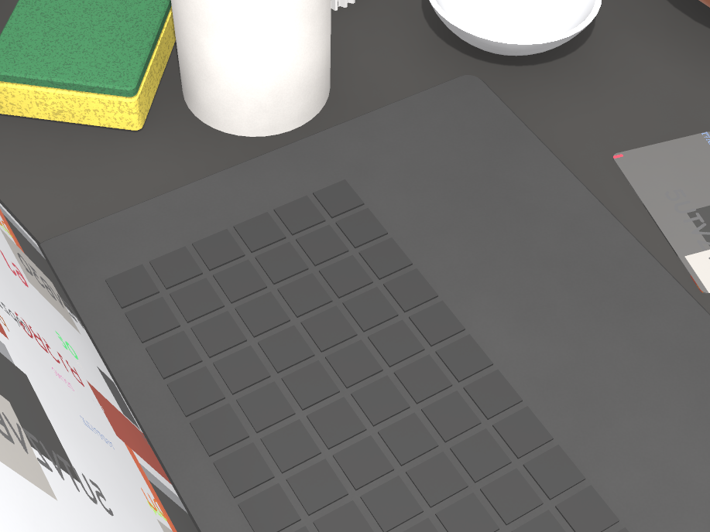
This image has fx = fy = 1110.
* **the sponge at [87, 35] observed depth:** 20.3 inches
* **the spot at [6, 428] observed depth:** 9 inches
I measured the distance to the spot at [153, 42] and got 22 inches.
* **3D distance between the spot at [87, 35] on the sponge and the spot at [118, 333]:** 6.8 inches
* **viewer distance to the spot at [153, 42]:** 22 inches
